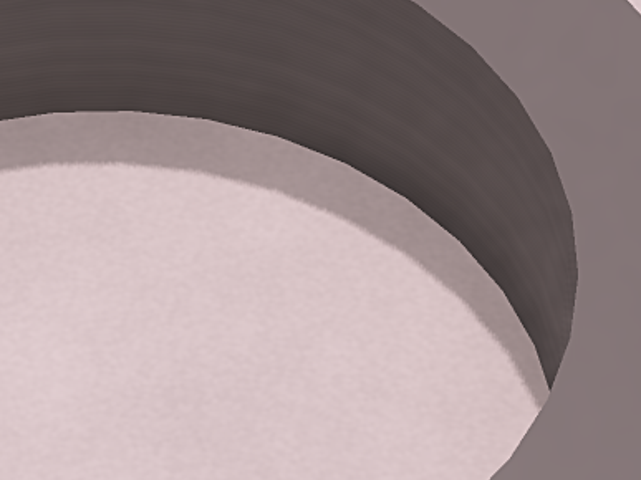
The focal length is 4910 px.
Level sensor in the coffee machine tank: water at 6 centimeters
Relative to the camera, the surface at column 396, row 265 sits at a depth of 42 centimeters.
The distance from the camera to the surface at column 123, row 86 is 42.9 centimeters.
